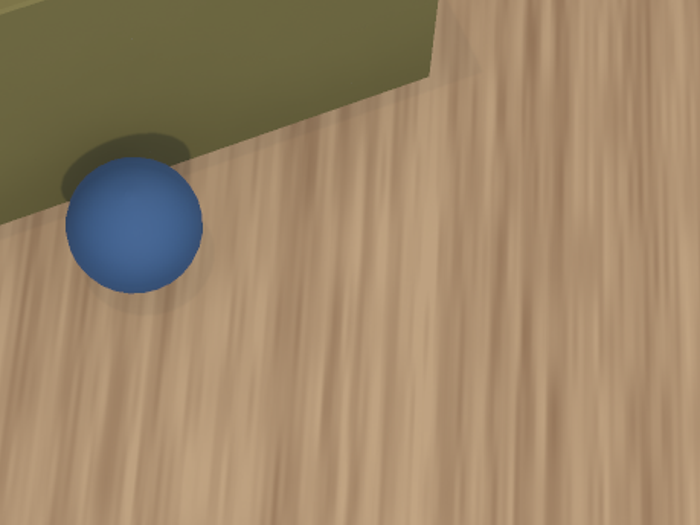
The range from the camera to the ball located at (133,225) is 45.7 cm.
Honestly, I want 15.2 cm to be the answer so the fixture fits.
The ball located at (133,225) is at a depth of 45.7 cm.
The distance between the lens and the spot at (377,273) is 49 cm.
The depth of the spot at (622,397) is 47.7 cm.
